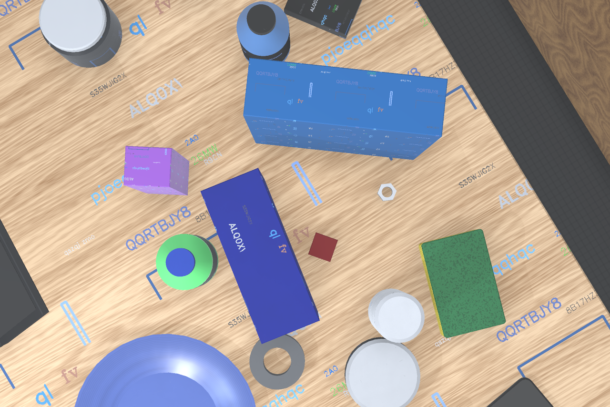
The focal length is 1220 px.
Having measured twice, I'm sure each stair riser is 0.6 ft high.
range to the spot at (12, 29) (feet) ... 4.7
